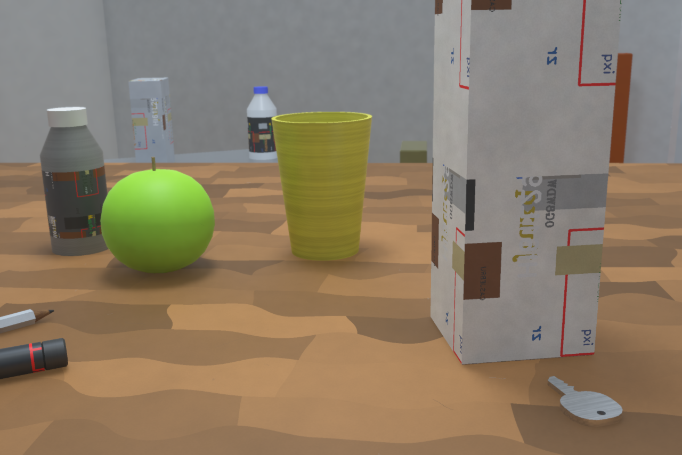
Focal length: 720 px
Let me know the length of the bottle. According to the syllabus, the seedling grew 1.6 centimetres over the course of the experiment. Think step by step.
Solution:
Depth ≈ 58.3 cm
Opposite edges: (66, 108), (83, 255)
Size in pixels = √((83 − 66)² + (255 − 108)²) = 148 px
Real size = depth × size in pixels ÷ focal length = 58.3 × 148 ÷ 720 = 12.0 cm
